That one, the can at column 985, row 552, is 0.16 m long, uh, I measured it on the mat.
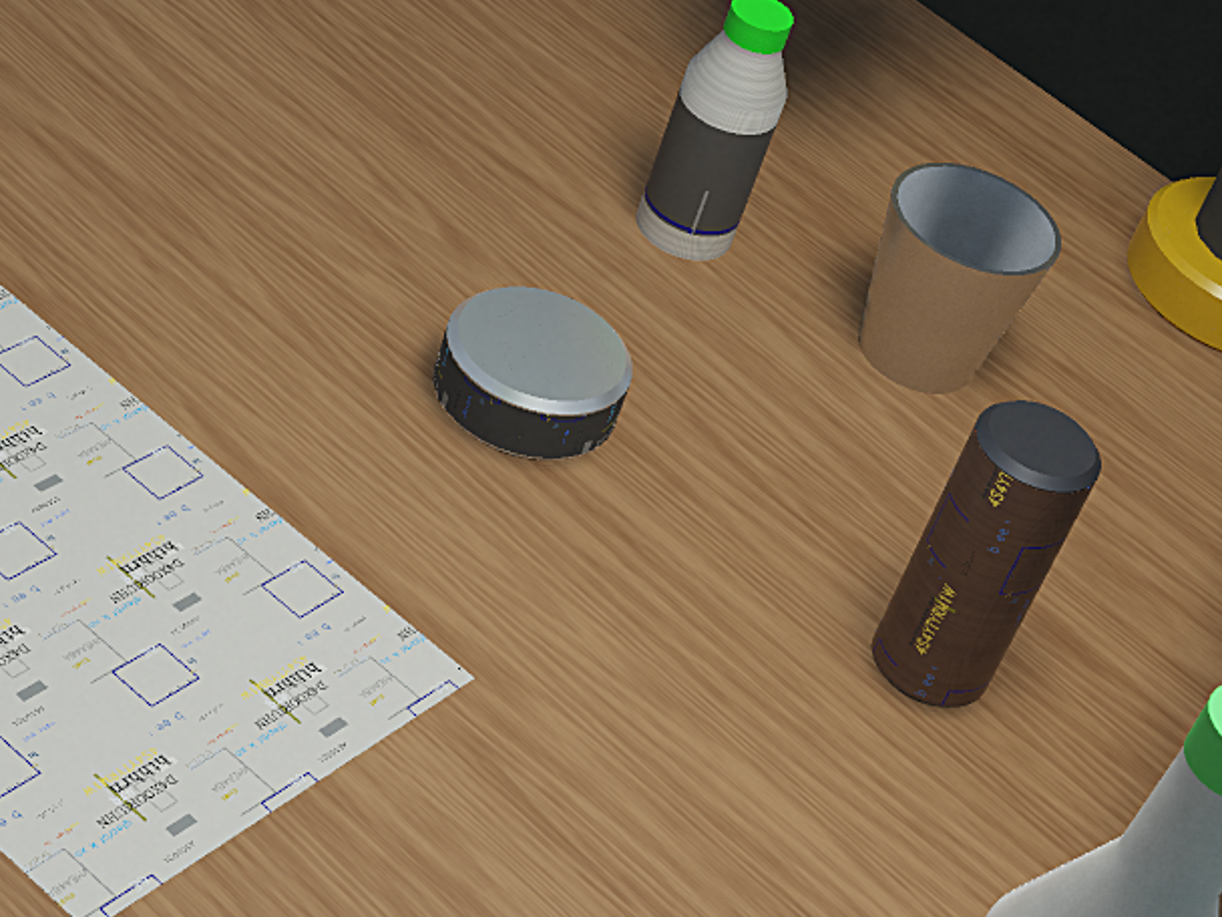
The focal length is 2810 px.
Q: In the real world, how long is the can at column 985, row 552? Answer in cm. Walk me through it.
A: Physical size = 16.0 cm (given)
Answer: 16.0 cm
